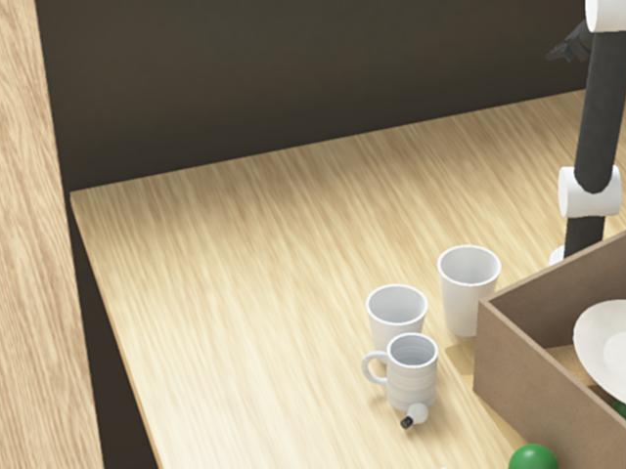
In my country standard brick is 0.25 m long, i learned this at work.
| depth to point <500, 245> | 2.45 m |
